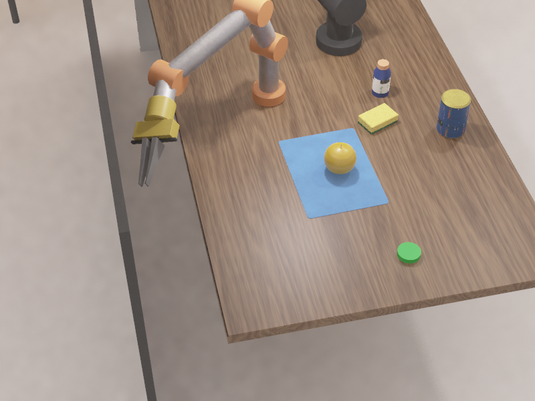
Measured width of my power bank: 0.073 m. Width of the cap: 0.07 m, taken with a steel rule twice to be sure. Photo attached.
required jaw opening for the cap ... 0.07 m
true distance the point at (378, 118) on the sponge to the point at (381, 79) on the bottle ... 0.16 m
